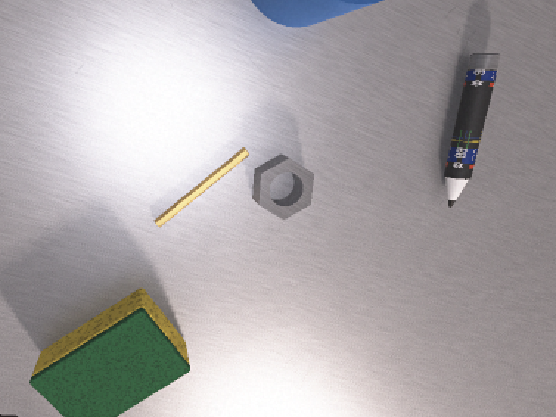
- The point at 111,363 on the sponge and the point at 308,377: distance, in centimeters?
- That's roughly 18.3cm.
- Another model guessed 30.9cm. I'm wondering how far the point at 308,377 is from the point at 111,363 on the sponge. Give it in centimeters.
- About 18.3cm.
